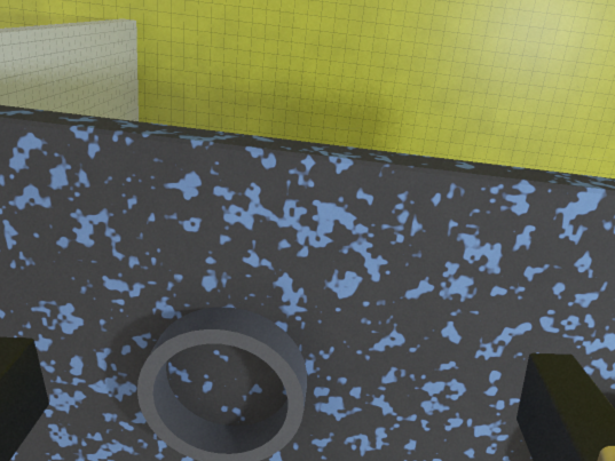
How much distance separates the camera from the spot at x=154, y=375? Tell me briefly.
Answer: 0.317 m from the camera.
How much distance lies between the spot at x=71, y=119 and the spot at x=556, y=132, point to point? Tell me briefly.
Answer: Close to 0.774 m.
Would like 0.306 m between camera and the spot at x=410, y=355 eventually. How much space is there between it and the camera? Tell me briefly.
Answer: It's roughly 0.327 m from the lens.
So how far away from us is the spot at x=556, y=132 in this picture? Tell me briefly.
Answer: I'd say 0.881 m.
